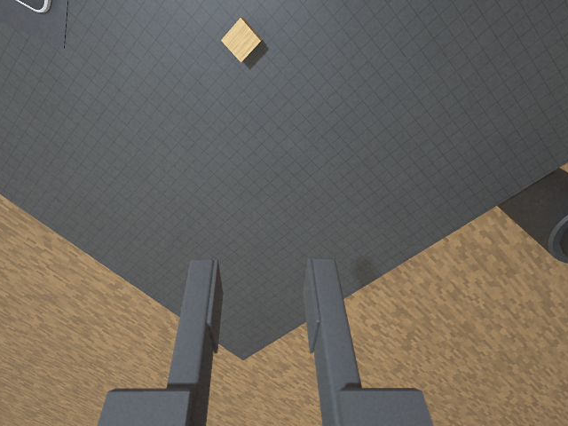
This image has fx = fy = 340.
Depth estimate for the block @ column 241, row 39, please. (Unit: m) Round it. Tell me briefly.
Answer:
Around 0.32 meters.
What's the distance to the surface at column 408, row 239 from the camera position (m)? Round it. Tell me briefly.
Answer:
Close to 0.46 meters.
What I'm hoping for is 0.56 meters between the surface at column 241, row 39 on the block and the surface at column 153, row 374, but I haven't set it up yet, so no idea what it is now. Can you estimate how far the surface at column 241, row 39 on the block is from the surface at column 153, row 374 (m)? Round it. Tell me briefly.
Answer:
It comes to 2.3 meters.
